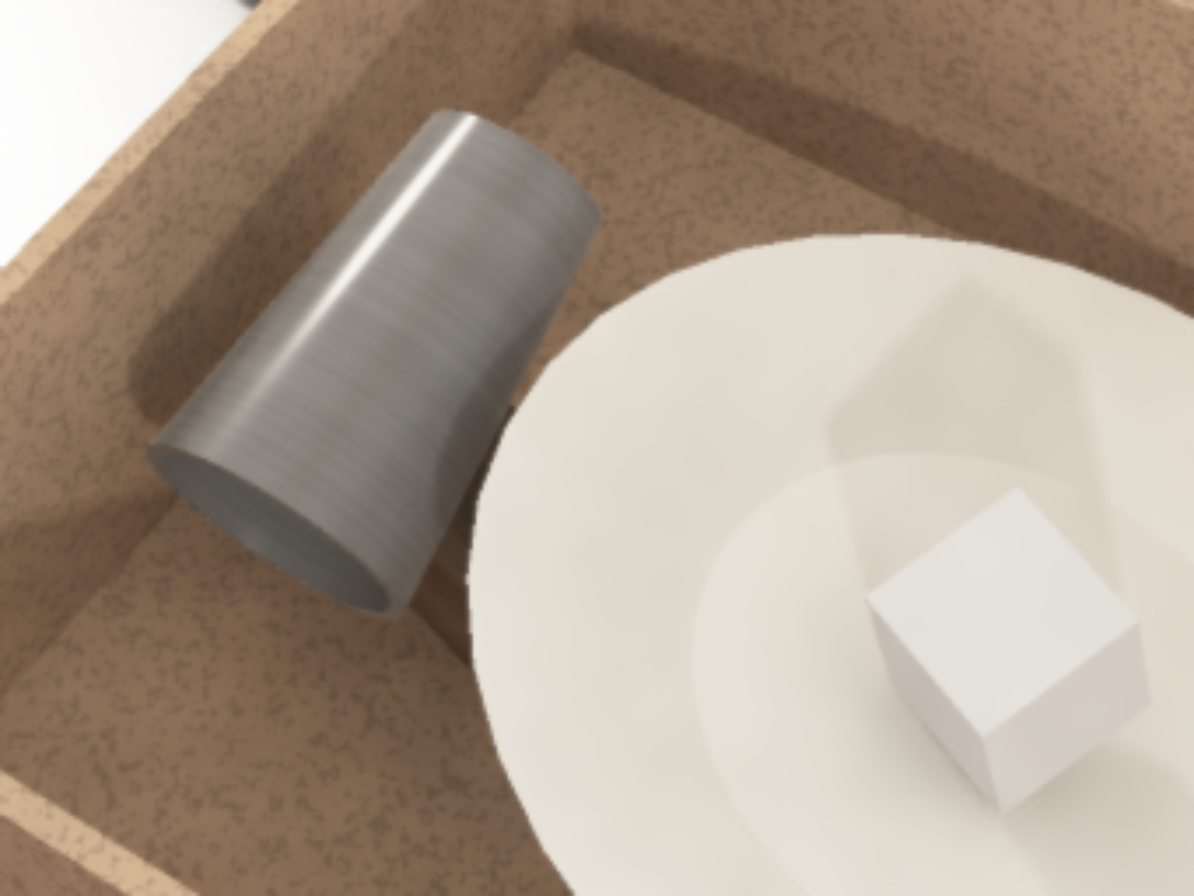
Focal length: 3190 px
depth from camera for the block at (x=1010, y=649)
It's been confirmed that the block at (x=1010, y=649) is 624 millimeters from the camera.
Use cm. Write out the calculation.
Distance: about 62.4 cm (given)
So the depth is 62.4 cm.
